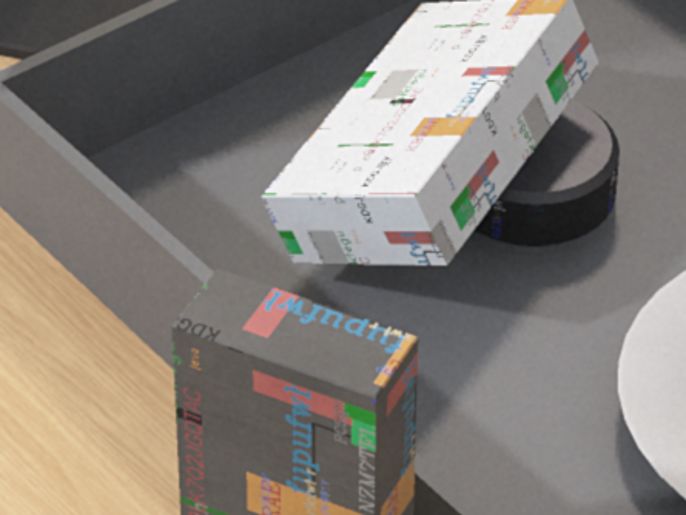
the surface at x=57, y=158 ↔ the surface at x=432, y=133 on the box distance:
7 inches.
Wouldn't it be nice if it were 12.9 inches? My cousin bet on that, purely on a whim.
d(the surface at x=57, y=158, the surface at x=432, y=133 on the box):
7 inches.
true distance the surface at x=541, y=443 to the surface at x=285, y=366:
9.3 inches.
